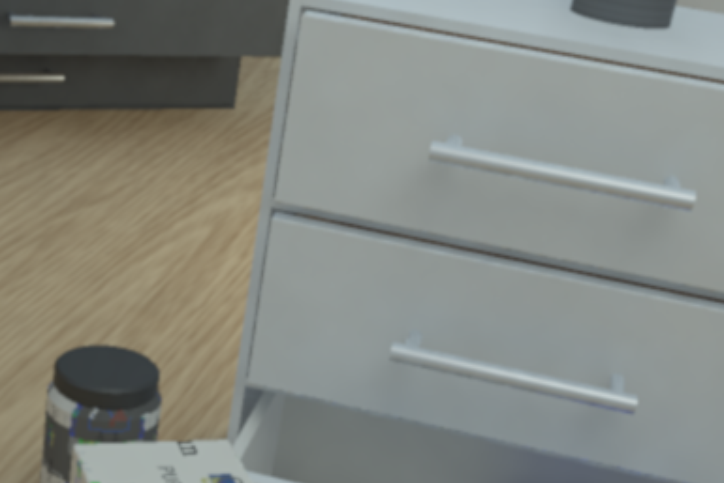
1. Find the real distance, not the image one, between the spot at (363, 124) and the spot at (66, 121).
about 107.3cm
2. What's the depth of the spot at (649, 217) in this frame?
about 76.3cm
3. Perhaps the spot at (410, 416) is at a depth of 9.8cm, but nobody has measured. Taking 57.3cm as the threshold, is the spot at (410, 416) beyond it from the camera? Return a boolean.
true
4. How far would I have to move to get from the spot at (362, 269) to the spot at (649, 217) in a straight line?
about 16.3cm
